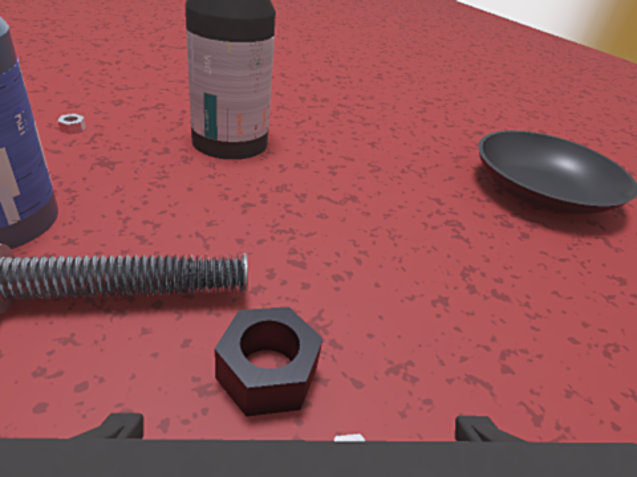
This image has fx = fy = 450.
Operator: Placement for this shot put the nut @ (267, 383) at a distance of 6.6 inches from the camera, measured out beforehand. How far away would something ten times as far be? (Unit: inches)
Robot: That would be 66 inches.
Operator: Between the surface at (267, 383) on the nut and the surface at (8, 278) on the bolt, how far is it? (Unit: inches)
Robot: I get 4.8 inches.
